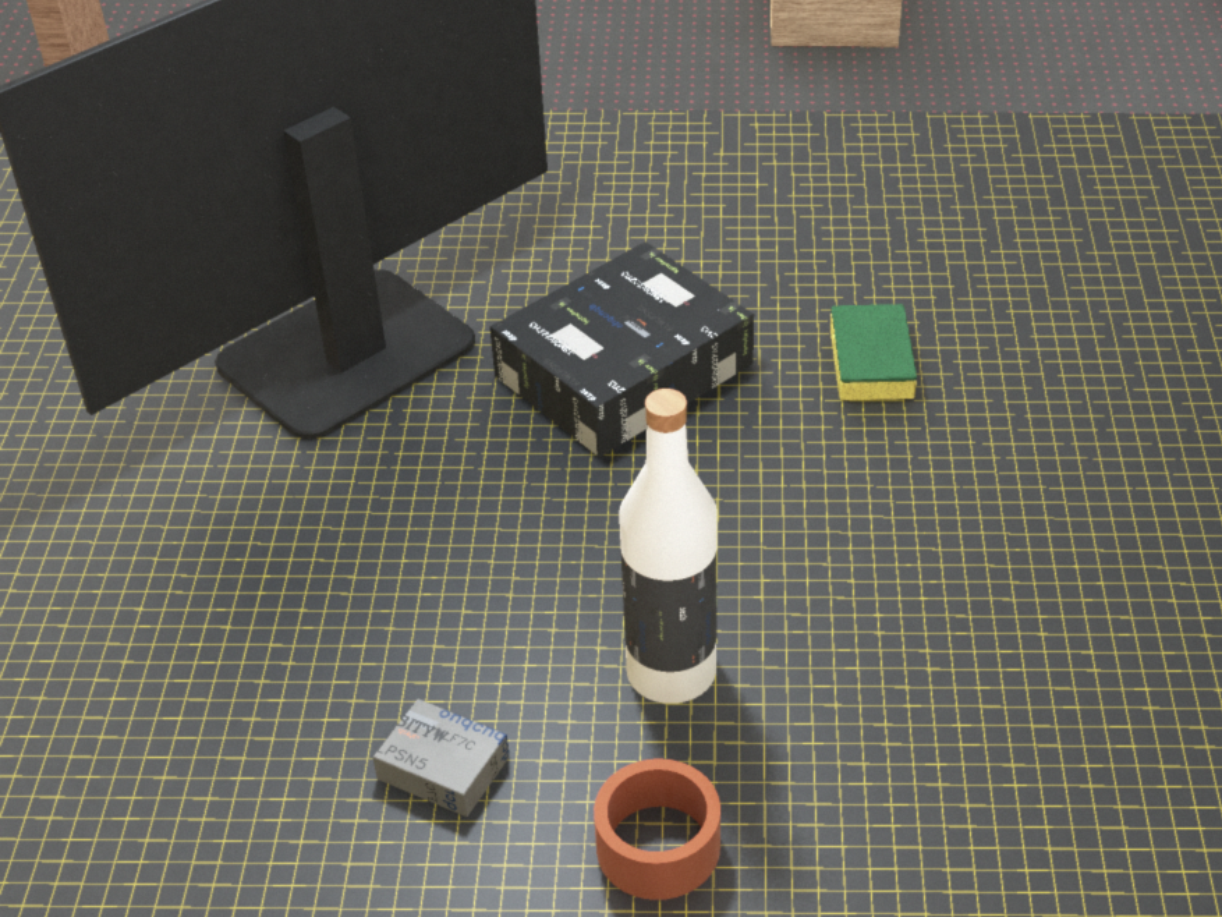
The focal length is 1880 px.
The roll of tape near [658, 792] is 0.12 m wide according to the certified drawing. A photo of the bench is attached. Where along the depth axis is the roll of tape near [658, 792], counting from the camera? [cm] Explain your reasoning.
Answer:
True span = 12.0 cm, as given
Opposite edges: (595, 829), (719, 829)
Span in the image = 719 - 595 = 124 px
Depth = focal length * true span / span in the image = 1880 * 12.0 / 124 = 181.9 cm
